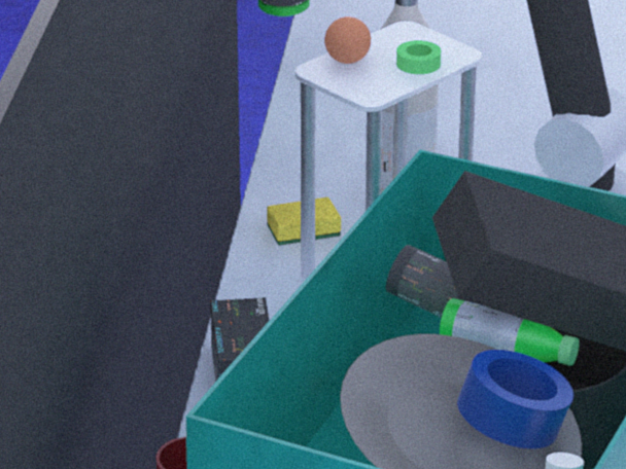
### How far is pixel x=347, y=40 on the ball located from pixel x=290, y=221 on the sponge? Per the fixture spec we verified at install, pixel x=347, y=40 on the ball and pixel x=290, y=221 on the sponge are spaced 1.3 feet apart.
1.3 feet

